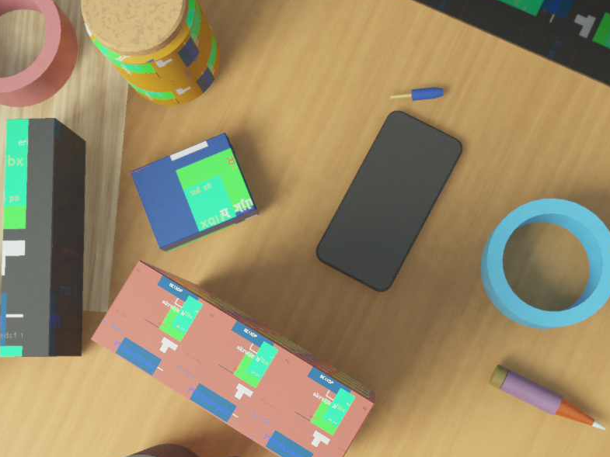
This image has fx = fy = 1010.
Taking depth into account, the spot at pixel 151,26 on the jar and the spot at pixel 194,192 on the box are 15.6 centimeters apart.
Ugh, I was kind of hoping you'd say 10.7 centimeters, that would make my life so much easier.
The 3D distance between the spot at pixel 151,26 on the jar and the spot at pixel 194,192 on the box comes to 15.6 centimeters.
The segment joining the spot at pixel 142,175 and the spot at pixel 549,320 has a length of 34.3 centimeters.
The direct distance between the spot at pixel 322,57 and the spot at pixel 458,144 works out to 13.8 centimeters.
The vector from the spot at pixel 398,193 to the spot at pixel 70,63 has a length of 30.1 centimeters.
